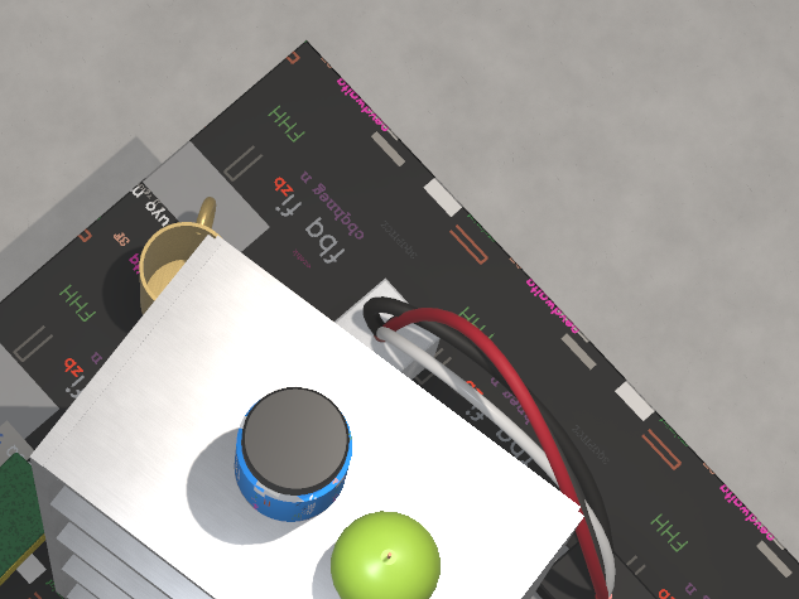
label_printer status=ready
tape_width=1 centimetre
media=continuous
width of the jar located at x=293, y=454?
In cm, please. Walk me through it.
Depth ≈ 219.1 cm
Endpoints: (237, 448), (350, 460)
Size in pixels = sqrt((350 - 237)^2 + (460 - 448)^2) = 114 px
Focal length ≈ 3410 px
Real size = depth * size in pixels / focal length = 219.1 * 114 / 3410 = 7.3 cm
